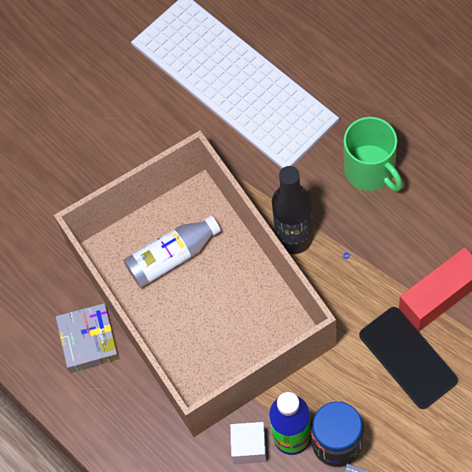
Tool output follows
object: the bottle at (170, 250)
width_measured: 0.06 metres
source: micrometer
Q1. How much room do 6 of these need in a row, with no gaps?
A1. 0.36 metres

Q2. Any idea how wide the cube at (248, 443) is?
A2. Around 0.06 metres

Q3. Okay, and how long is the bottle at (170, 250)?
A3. Around 0.19 metres

